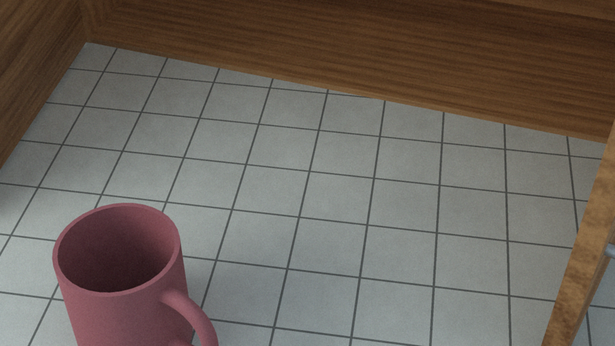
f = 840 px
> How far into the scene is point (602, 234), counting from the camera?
16.6 inches
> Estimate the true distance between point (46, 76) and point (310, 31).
9.6 inches
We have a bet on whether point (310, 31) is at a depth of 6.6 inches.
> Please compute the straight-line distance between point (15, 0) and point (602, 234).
18.2 inches
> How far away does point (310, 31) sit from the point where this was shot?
31 inches
